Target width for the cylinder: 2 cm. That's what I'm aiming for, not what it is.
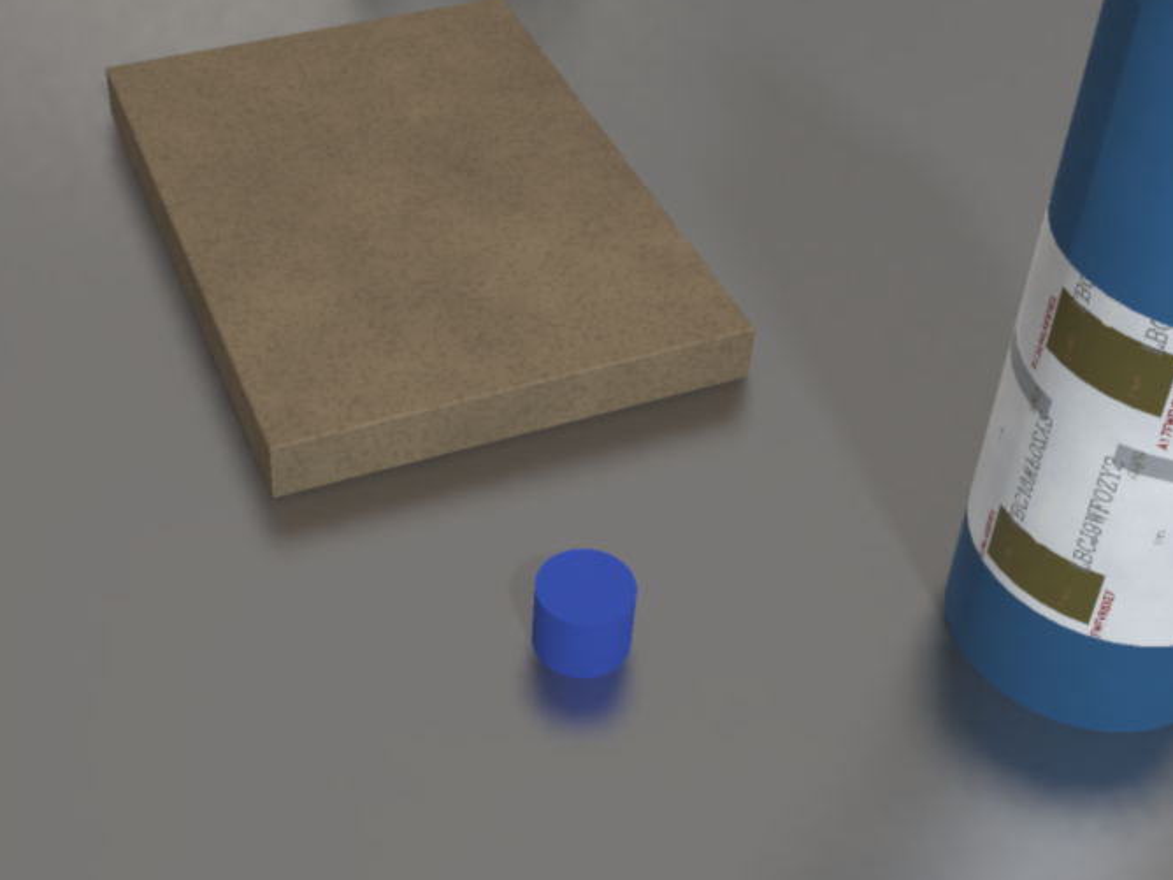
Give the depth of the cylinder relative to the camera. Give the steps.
Real size ≈ 3.0 cm
Edges: (534, 610), (633, 616)
Apparent size = √((633 − 534)² + (616 − 610)²) = 99 px
Focal length ≈ 1870 px
Depth = focal length × real size / apparent size = 1870 × 3.0 / 99 = 56.7 cm
